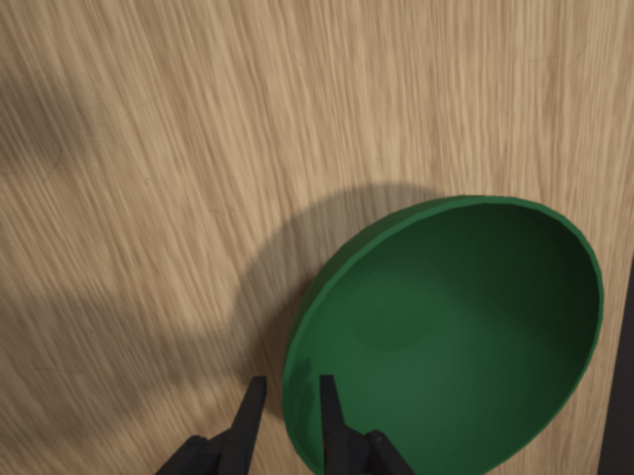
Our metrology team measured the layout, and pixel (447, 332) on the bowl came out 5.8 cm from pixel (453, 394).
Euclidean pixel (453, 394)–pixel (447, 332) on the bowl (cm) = 5.8
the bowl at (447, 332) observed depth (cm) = 32.1
